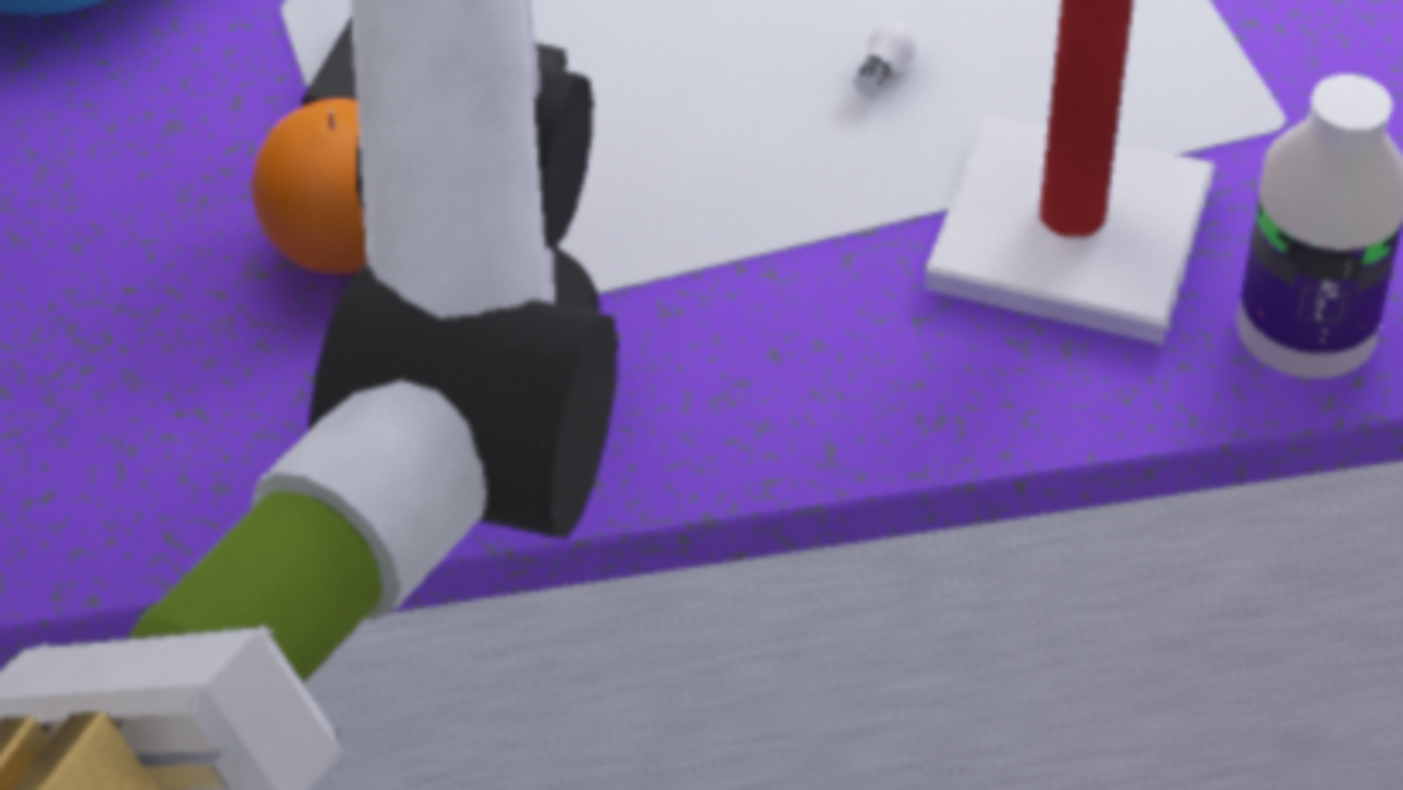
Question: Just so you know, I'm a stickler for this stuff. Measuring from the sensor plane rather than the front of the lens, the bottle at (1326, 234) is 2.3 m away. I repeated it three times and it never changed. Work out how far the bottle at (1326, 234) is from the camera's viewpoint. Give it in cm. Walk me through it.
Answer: Distance = 230.0 cm (your figure)
No estimate is needed, so the answer is 230.0 cm.
